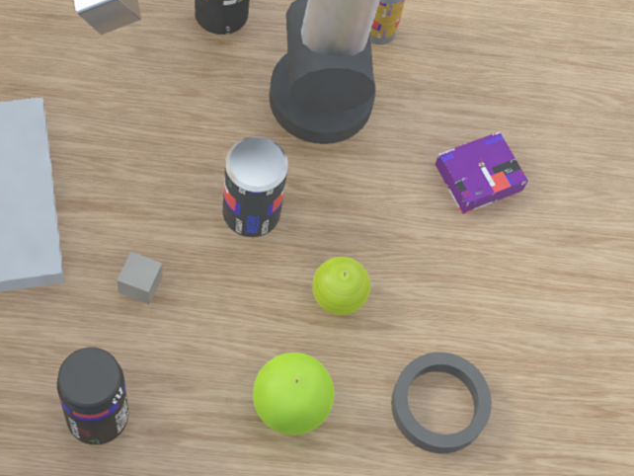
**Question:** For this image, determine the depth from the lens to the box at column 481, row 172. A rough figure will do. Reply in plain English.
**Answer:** Close to 5 ft.

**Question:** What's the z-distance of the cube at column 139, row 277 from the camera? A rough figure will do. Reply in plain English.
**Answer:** The camera is 4 ft from the cube at column 139, row 277.

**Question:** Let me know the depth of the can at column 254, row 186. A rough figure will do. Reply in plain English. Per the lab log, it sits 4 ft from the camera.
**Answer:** 4 ft.

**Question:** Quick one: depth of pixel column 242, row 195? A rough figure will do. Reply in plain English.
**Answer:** Depth: 4 ft.

